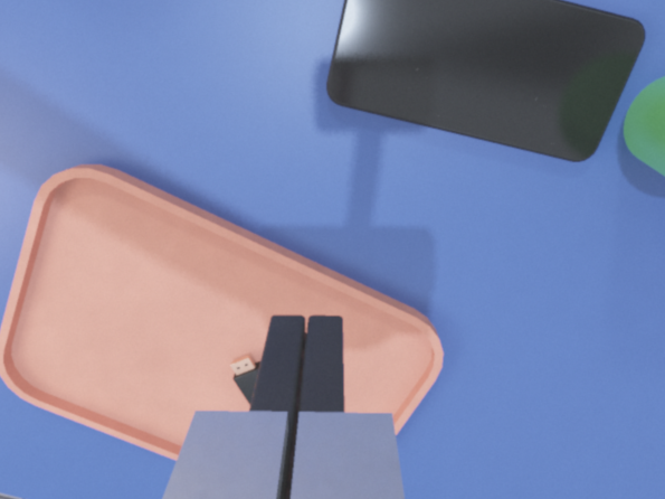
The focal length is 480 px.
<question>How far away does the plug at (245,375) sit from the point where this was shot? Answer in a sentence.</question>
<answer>The range from the camera to the plug at (245,375) is 316 mm.</answer>
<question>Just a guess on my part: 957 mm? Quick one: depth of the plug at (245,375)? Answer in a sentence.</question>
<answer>Seen from the camera, the plug at (245,375) lies at a depth of 316 mm.</answer>
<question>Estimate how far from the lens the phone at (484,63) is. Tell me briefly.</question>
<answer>The phone at (484,63) is at a depth of 245 mm.</answer>
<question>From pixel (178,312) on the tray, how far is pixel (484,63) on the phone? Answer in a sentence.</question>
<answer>The segment joining pixel (178,312) on the tray and pixel (484,63) on the phone has a length of 234 mm.</answer>
